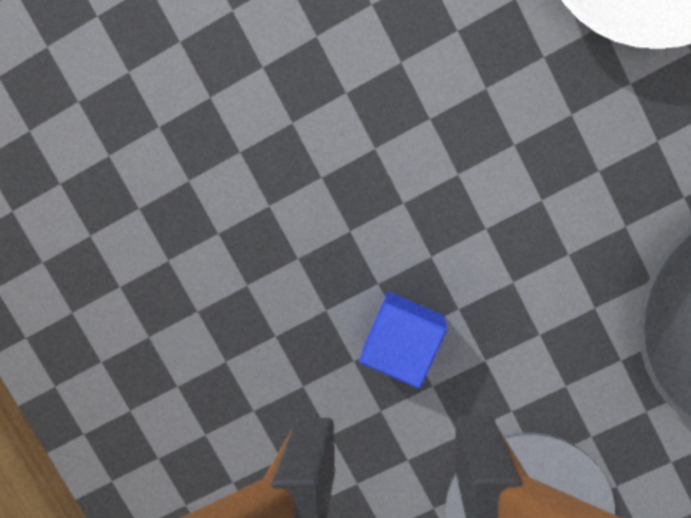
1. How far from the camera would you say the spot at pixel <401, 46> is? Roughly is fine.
approximately 35 centimeters
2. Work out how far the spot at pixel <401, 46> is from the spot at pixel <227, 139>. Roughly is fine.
approximately 11 centimeters
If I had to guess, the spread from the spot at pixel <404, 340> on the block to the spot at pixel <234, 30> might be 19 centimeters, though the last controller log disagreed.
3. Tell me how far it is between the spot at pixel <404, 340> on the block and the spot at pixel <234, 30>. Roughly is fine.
approximately 20 centimeters
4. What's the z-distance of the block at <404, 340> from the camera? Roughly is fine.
approximately 33 centimeters
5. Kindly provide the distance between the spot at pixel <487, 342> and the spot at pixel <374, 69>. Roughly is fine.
approximately 17 centimeters
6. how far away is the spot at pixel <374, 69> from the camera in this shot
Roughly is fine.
approximately 35 centimeters
